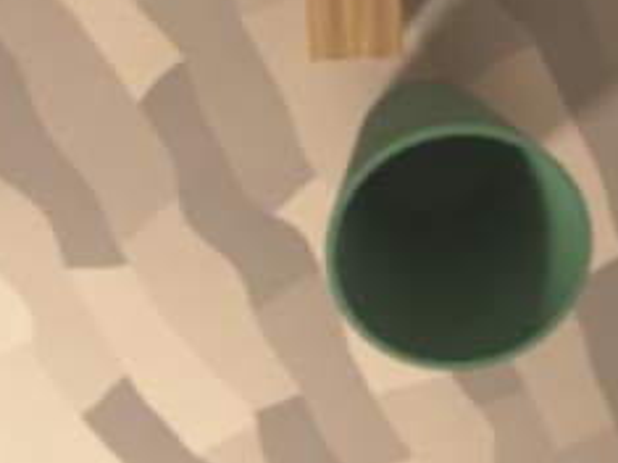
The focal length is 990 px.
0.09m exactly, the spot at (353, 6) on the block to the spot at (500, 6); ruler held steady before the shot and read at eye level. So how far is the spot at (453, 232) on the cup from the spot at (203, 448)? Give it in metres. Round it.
0.22m
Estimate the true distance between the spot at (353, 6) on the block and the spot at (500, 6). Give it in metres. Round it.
0.09m
